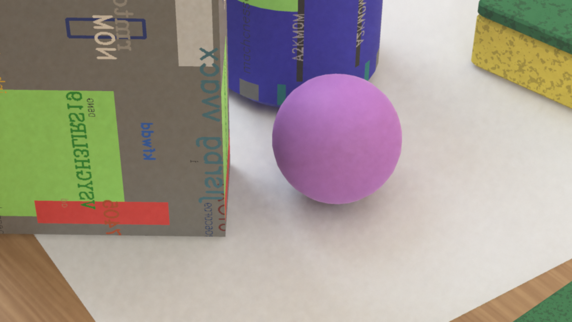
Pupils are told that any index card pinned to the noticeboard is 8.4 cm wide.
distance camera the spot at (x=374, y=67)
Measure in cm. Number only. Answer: 49.6
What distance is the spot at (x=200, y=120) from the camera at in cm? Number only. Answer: 40
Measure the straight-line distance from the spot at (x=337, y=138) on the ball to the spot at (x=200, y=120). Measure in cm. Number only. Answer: 4.8
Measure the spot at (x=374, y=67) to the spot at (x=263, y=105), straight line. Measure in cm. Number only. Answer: 4.7
